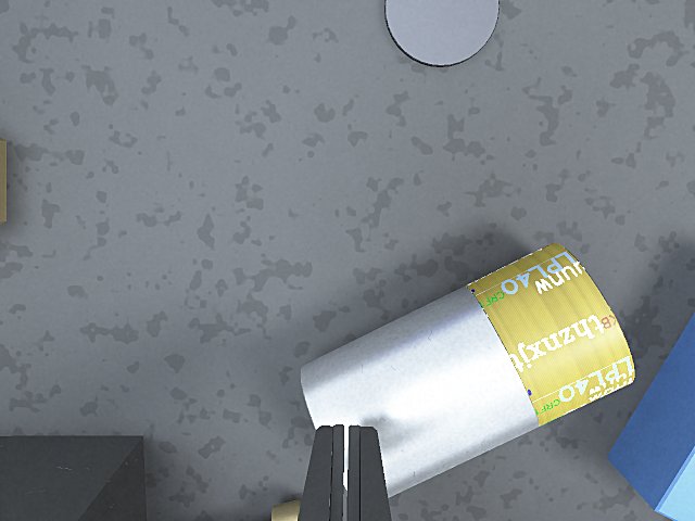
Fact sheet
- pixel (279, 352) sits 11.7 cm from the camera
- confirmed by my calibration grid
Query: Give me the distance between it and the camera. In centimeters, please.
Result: 11.7 cm
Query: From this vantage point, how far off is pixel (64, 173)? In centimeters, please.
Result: 11.3 cm
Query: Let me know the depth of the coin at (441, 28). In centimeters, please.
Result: 10.8 cm
